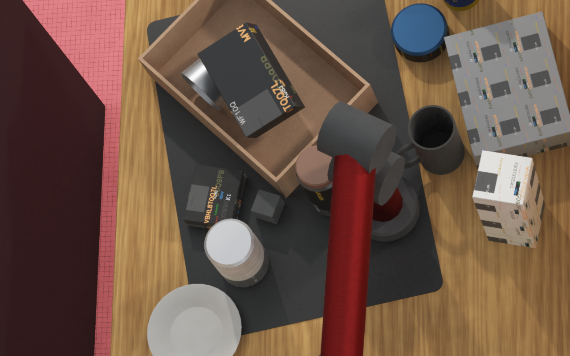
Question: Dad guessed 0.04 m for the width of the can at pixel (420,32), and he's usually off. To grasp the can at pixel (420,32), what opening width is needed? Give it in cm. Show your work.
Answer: Depth: about 326.8 cm
Edges: (394, 43), (446, 22)
Apparent span = sqrt((446 - 394)^2 + (43 - 22)^2) = 56 px
Focal length: about 2190 px
True span = depth * apparent span / focal length = 326.8 * 56 / 2190 = 8.4 cm
